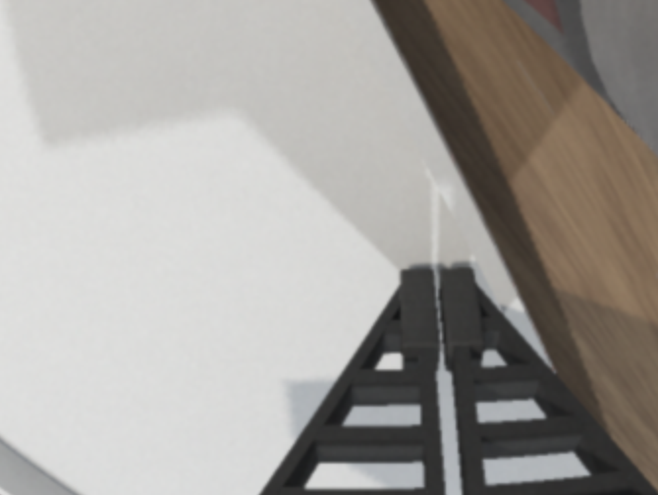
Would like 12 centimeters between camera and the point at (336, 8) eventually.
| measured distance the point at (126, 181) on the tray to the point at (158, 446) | 8.6 centimeters. |
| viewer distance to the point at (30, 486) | 16.8 centimeters. |
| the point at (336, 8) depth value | 9.4 centimeters. |
